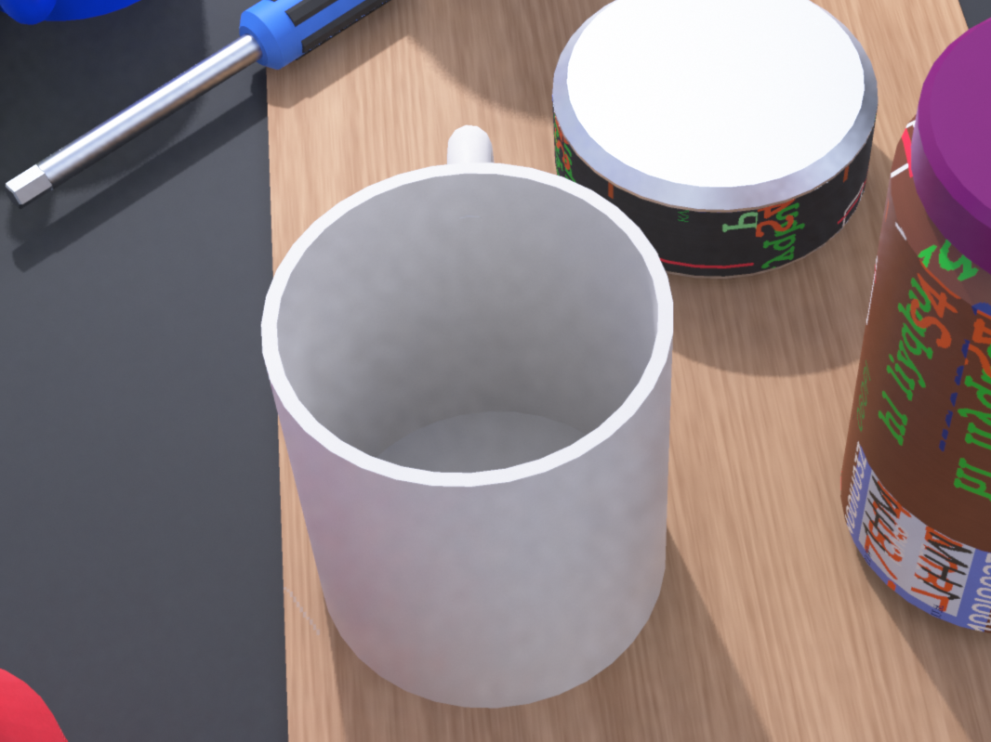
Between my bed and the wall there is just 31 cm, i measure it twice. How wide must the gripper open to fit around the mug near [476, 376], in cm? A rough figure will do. 8
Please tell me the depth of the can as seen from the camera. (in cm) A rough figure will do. 49
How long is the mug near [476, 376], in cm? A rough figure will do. 12
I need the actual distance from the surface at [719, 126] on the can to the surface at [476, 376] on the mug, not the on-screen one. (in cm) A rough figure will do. 9
